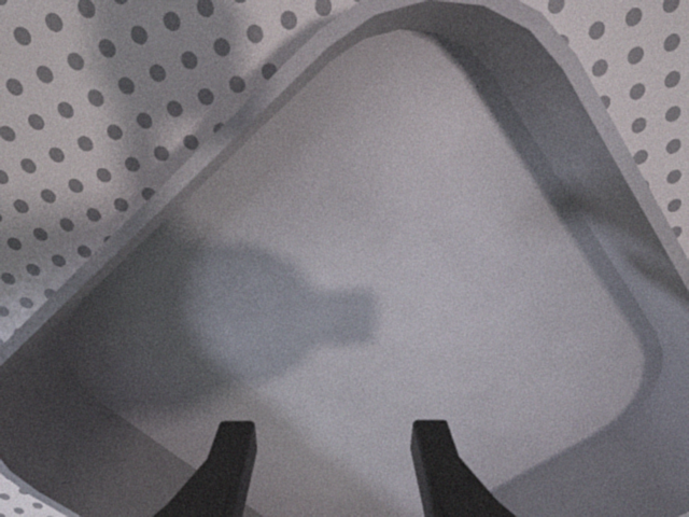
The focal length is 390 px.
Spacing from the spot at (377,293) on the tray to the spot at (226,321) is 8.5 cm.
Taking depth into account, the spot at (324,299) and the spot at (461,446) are 14.1 cm apart.
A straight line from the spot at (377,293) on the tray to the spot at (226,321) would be 8.5 cm long.
